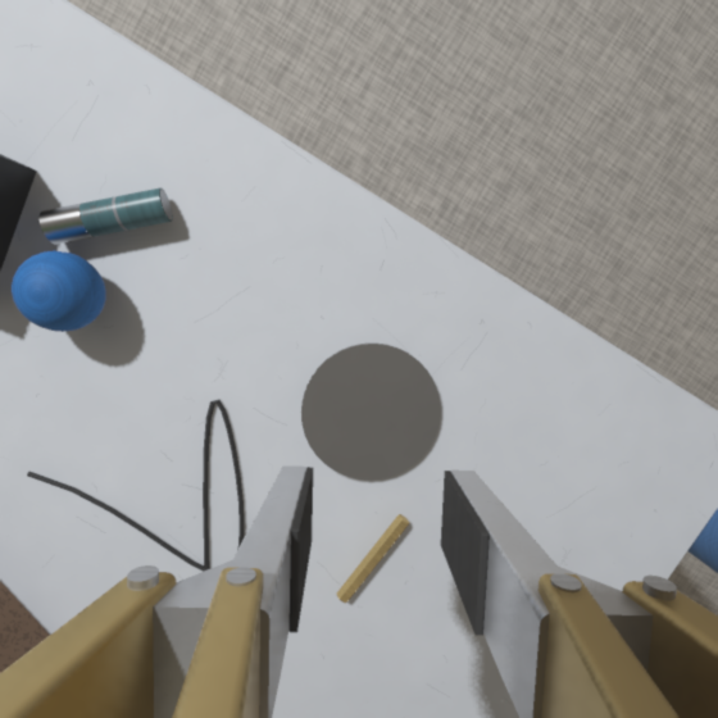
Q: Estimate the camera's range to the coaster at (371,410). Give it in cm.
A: 29.8 cm.
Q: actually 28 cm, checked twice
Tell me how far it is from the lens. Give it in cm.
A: 28 cm.
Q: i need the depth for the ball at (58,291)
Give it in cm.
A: 22.5 cm.
